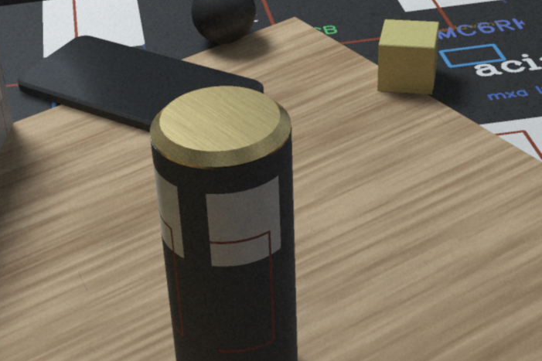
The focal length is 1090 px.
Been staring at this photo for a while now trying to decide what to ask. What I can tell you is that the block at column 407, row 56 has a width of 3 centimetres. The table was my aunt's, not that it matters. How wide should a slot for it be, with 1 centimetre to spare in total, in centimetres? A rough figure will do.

4 centimetres

